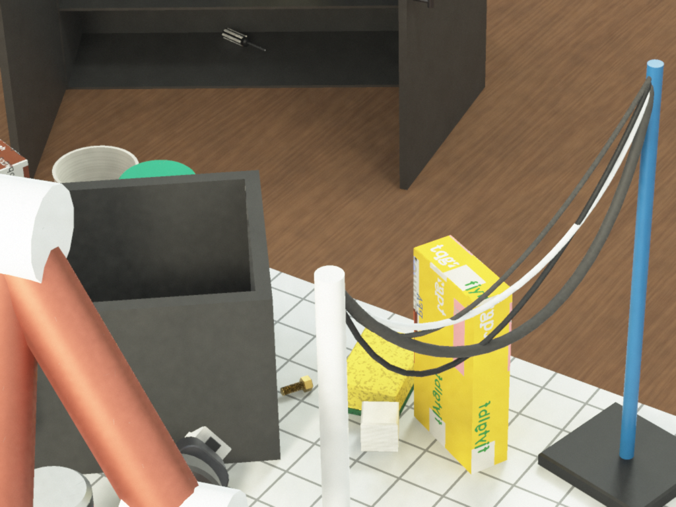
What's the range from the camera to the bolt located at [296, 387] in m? I'd say 1.84 metres.
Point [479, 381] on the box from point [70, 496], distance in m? Around 0.36 metres.
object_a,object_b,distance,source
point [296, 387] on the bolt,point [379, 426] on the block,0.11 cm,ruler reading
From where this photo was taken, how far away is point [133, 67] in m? Roughly 3.84 metres.
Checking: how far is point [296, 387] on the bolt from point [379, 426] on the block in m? That 0.11 cm doesn't fit this picture. I'd estimate 0.11 metres.
